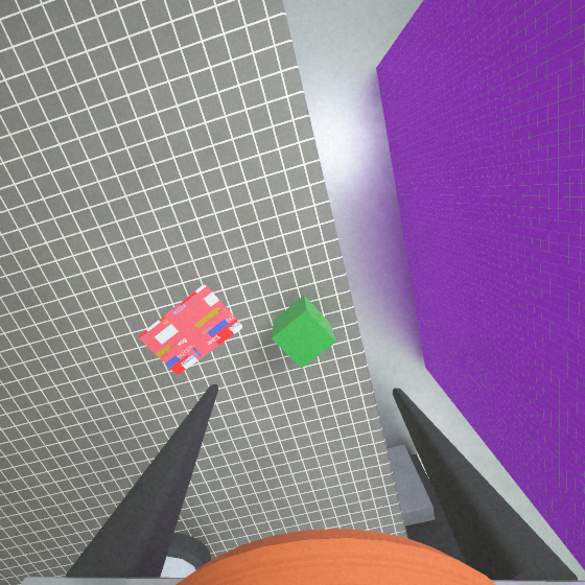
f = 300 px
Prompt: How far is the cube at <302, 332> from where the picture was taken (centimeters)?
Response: Approx. 24.5 cm

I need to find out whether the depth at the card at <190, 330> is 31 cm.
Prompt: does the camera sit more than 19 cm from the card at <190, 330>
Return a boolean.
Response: True

